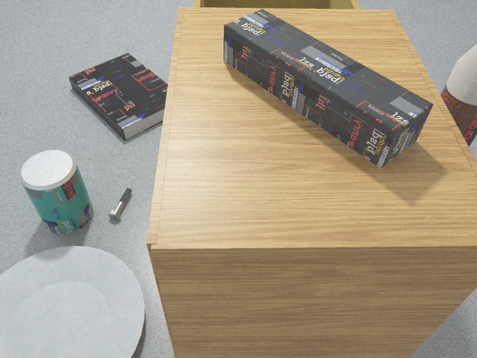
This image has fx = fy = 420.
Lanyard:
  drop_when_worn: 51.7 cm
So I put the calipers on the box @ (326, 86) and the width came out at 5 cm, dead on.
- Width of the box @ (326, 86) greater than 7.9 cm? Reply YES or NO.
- NO
